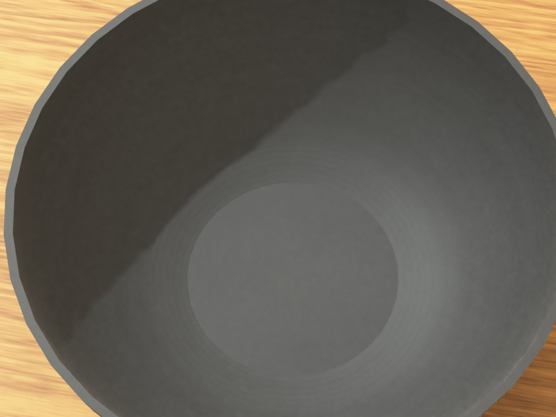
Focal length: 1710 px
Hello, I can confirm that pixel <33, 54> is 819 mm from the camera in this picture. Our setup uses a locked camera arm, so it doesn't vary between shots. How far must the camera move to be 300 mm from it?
519 mm
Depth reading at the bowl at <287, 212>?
775 mm
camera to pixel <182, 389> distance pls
728 mm
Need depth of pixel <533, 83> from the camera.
714 mm
